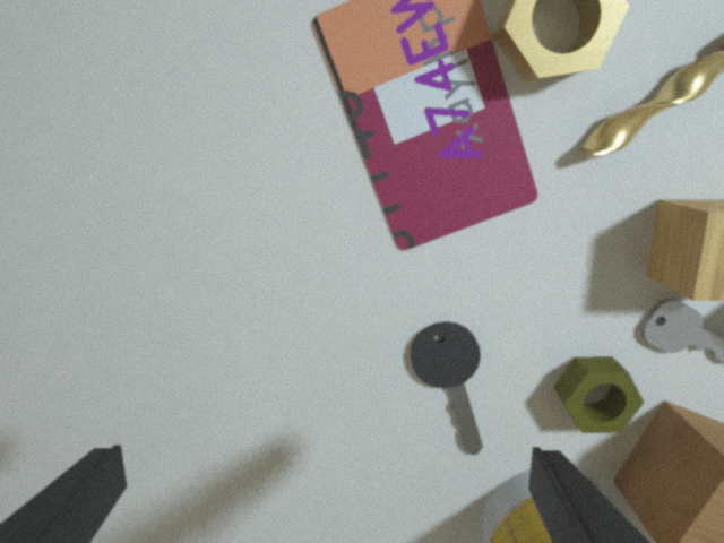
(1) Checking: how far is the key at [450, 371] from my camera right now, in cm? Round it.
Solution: Approx. 20 centimeters.
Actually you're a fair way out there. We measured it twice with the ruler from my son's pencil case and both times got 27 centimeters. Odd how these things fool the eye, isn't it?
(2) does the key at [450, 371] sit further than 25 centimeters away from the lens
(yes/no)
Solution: Yes.
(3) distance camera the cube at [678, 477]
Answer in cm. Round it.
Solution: Approx. 25 centimeters.
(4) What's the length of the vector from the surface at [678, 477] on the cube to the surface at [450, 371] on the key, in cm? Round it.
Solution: Approx. 12 centimeters.
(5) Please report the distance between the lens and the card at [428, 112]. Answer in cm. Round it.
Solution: Approx. 24 centimeters.
